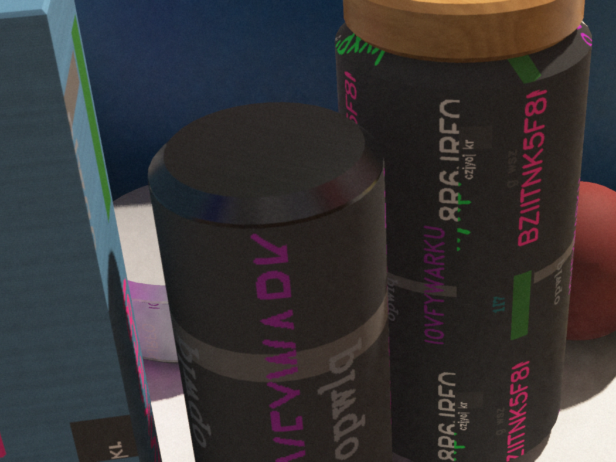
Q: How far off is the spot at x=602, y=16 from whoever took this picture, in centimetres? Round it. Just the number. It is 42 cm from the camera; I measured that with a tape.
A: 42
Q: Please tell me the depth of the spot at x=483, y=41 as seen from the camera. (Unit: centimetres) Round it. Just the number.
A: 25
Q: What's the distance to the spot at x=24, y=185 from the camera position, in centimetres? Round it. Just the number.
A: 21
